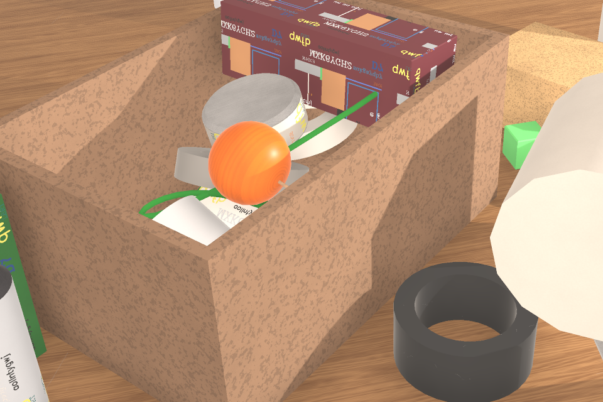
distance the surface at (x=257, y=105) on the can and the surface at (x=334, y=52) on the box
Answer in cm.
Roughly 8.2 centimetres
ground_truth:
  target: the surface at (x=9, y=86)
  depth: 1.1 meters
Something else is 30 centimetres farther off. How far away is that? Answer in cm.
140 centimetres
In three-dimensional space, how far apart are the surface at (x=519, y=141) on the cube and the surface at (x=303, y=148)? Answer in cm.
Roughly 22.7 centimetres
